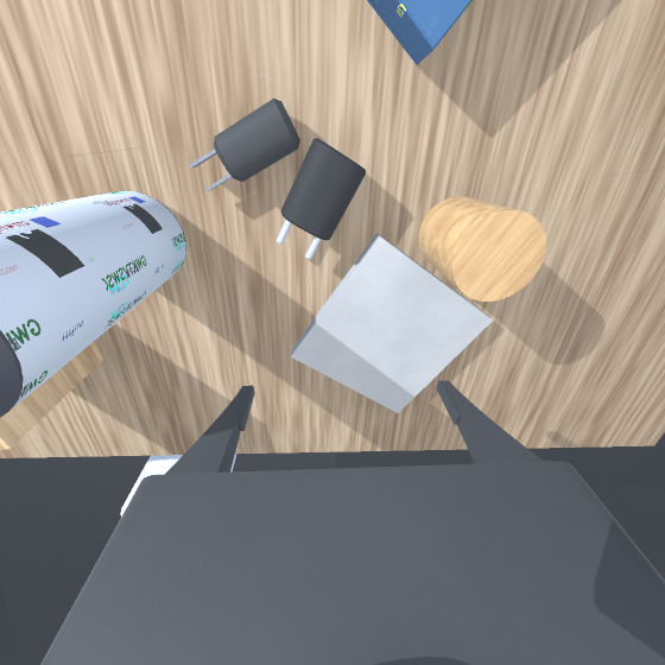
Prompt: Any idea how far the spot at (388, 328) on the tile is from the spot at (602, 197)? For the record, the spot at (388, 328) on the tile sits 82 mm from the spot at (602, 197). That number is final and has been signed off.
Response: 82 mm

